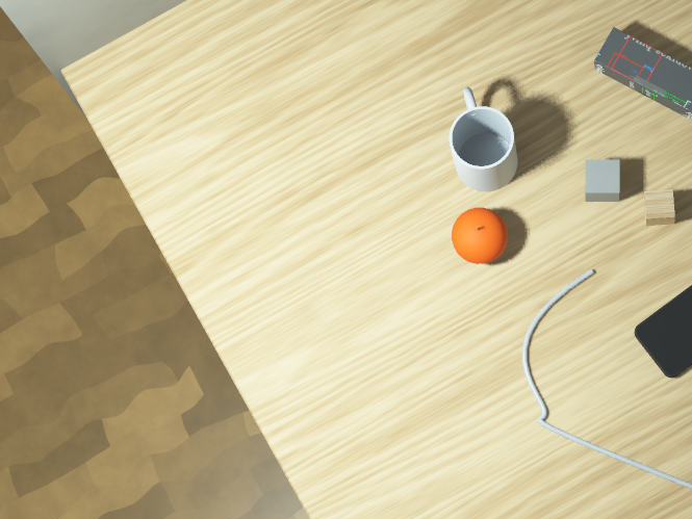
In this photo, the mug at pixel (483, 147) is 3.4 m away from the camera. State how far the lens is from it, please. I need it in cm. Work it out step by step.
Distance ≈ 340.0 cm, as given
So the depth is 340.0 cm.
